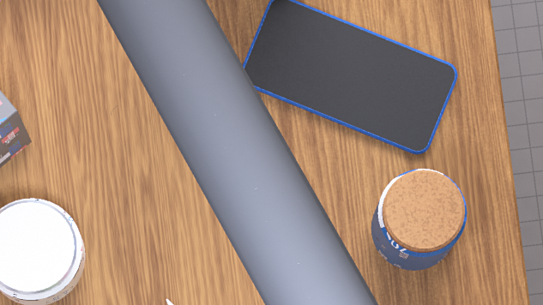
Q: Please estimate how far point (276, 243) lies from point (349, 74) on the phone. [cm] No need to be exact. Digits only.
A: 78
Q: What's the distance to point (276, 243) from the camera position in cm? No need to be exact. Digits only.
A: 209
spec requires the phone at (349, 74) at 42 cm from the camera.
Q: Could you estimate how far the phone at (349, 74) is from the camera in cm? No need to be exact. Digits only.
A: 287
